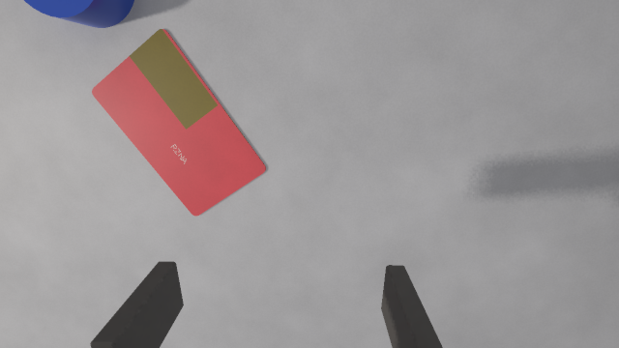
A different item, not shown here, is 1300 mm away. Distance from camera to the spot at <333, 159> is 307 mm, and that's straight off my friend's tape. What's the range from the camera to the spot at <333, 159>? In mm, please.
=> 307 mm
